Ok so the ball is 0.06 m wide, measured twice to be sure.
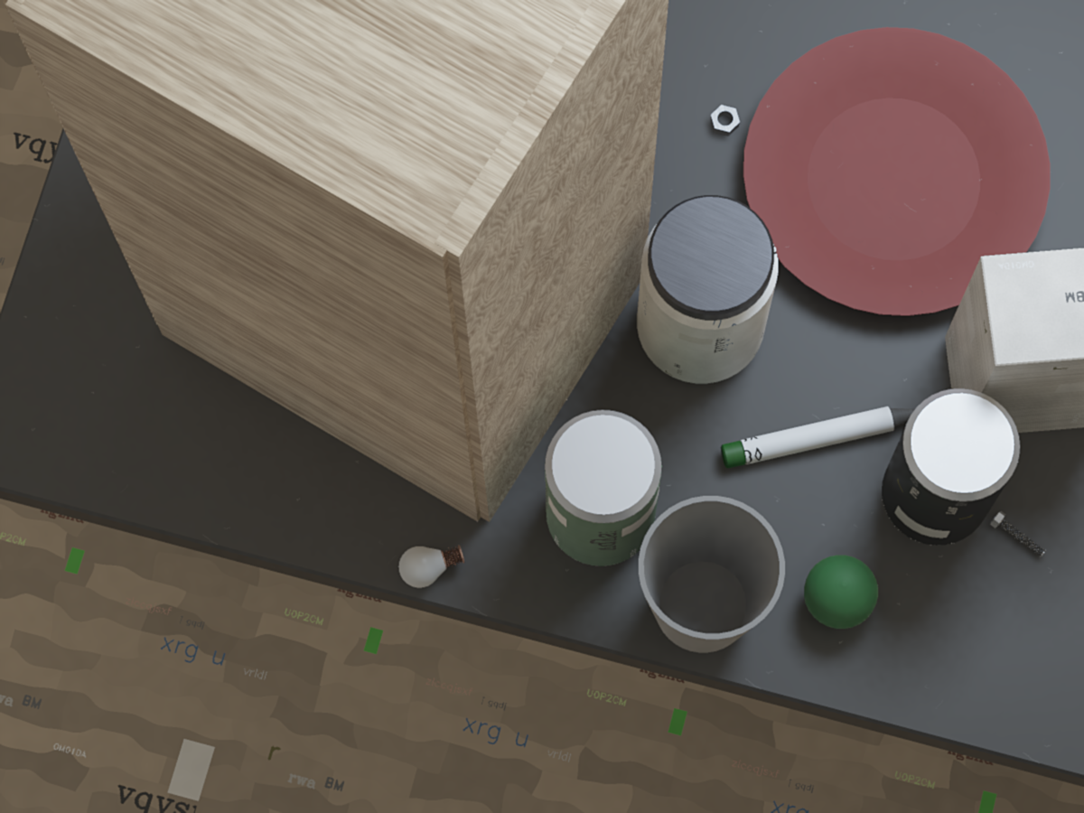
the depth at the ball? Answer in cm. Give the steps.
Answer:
Physical size ≈ 6.0 cm (your figure)
Endpoints: (804, 591), (877, 591)
Apparent size = 877 - 804 = 73 px
Focal length ≈ 2780 px
Depth = focal length × physical size / apparent size = 2780 × 6.0 / 73 = 228.5 cm
